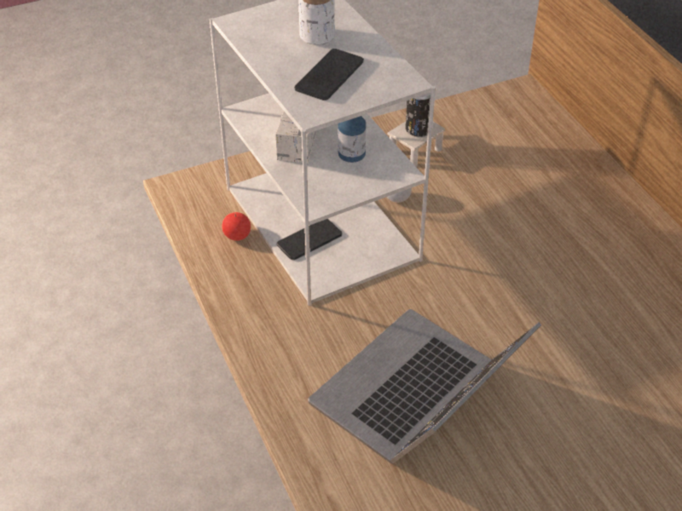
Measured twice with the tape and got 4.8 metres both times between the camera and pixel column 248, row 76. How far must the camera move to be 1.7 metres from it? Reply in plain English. That comes to 3.1 metres.
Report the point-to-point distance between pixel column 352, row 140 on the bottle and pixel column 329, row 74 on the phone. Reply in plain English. I get 0.21 metres.
